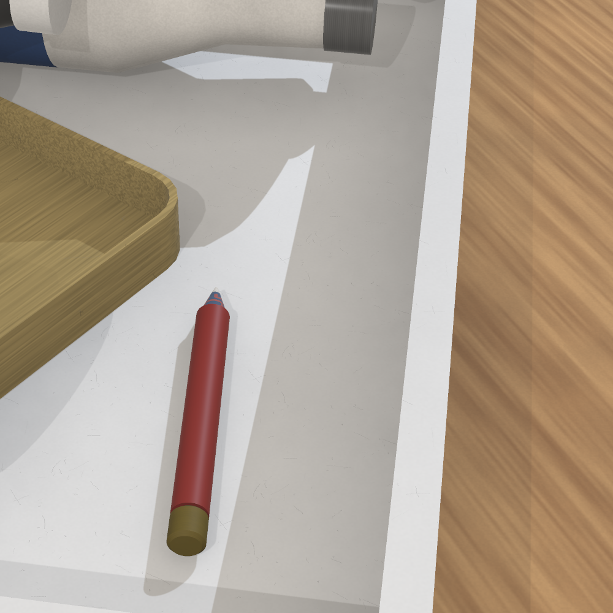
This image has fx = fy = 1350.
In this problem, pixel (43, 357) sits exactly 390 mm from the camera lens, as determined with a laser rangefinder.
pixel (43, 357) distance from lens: 390 mm
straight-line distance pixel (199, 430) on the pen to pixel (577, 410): 110 mm
